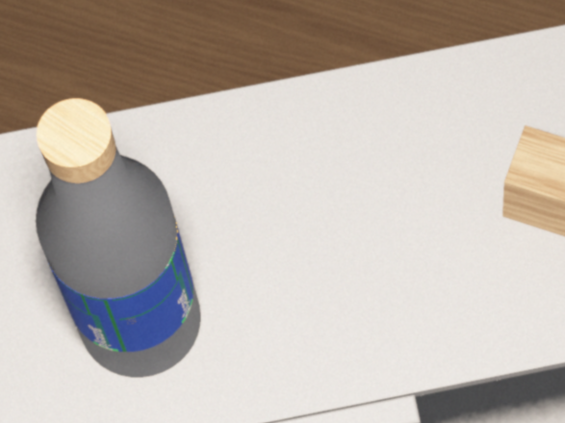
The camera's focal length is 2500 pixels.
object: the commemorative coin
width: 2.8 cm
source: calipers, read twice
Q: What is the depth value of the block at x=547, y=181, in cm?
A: Roughly 118.9 cm.
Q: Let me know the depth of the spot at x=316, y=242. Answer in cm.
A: Roughly 123.5 cm.
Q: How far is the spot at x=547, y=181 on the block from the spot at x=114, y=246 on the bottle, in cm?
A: Roughly 23.2 cm.
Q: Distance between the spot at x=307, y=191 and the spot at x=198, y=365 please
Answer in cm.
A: Roughly 10.4 cm.
